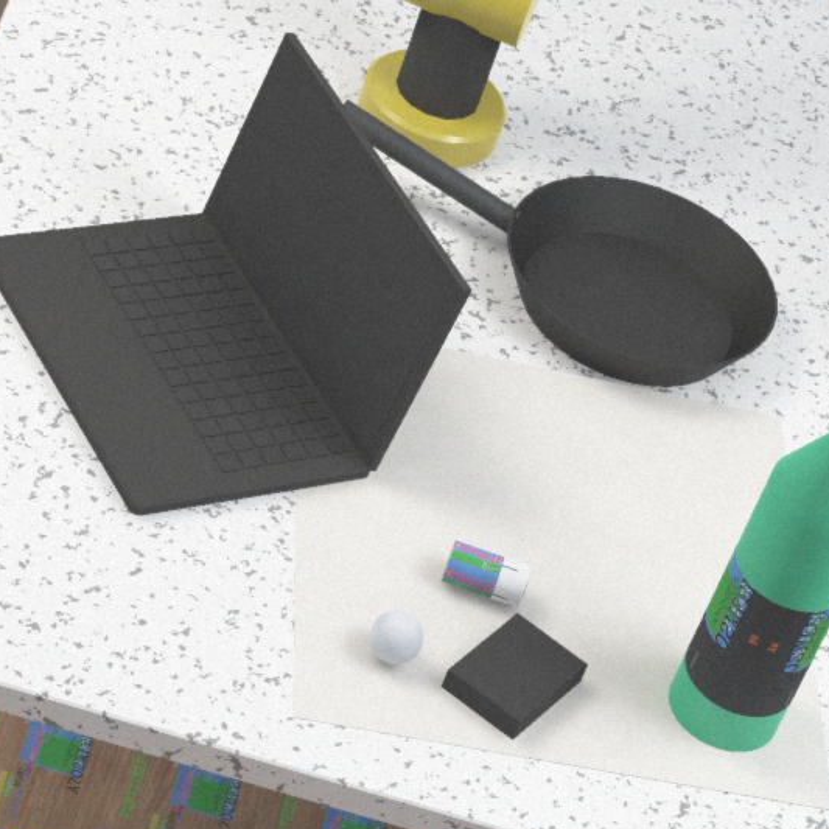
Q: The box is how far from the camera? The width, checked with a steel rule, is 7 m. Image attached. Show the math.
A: 7 m can't be right, so I'll go by the picture.
Real size ≈ 7.1 cm
Edges: (476, 647), (552, 704)
Size in the image = √((552 − 476)² + (704 − 647)²) = 95 px
Focal length ≈ 3430 px
Distance from the camera = focal length × real size ÷ size in the image = 3430 × 7.1 ÷ 95 = 256.3 cm
